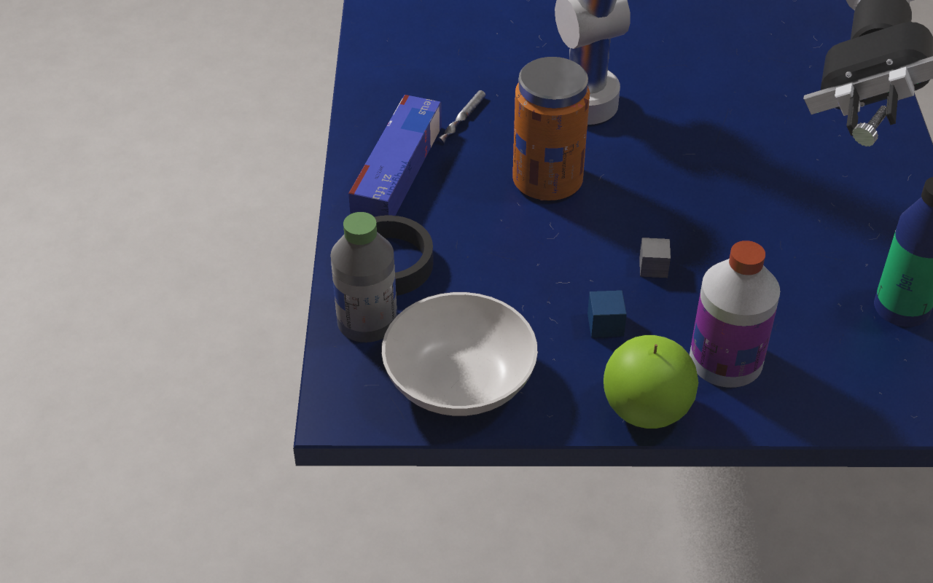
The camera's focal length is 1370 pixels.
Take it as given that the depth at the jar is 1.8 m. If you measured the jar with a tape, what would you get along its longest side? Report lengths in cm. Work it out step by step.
Depth = 180.0 cm (your figure)
Edges: (547, 200), (554, 56)
Apparent size = √((554 − 547)² + (200 − 56)²) = 144 px
True size = depth × apparent size ÷ focal length = 180.0 × 144 ÷ 1370 = 18.9 cm
